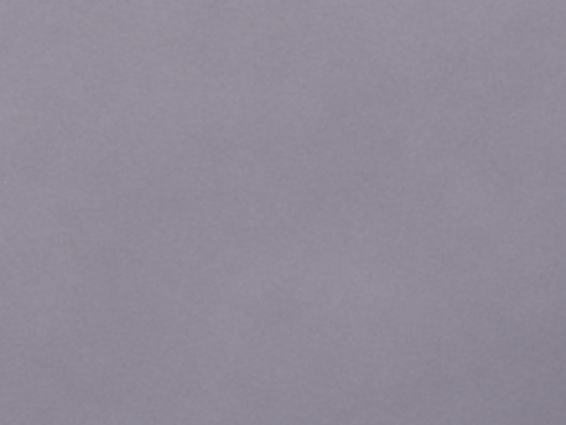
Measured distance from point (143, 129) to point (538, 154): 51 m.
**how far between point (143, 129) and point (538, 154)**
Roughly 51 mm. The 51 m figure must have the wrong number or unit.

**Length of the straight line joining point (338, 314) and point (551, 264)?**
It's about 28 mm.

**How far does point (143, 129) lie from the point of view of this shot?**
That's 915 mm.

